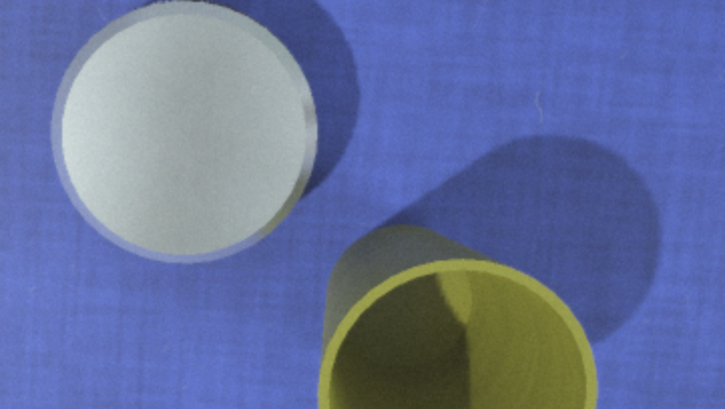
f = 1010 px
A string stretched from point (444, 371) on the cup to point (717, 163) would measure 5 inches.
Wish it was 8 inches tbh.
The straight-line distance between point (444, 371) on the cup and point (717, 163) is 5 inches.
